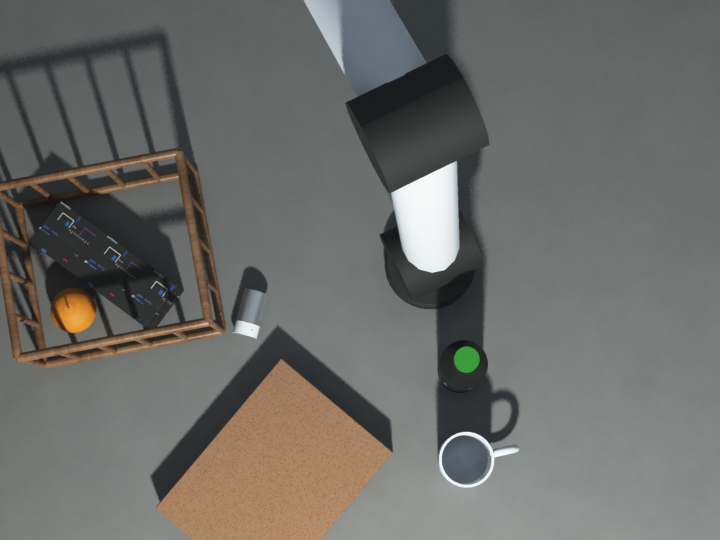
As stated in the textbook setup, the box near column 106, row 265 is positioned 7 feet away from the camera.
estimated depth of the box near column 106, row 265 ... 7 feet
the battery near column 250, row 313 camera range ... 7 feet
